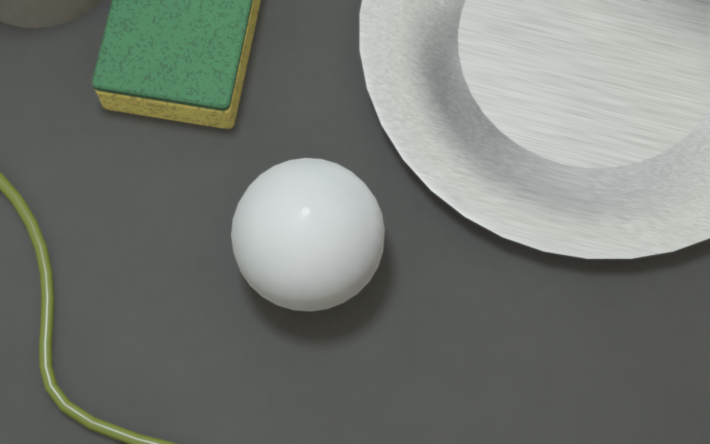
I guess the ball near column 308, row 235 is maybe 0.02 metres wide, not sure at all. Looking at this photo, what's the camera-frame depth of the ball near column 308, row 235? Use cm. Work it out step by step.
True size ≈ 6.5 cm
Edge pixels: (254, 181), (361, 288)
Size in pixels = sqrt((361 - 254)^2 + (288 - 181)^2) = 151 px
Focal length ≈ 1330 px
Distance from the camera = focal length * true size / size in pixels = 1330 * 6.5 / 151 = 57.3 cm
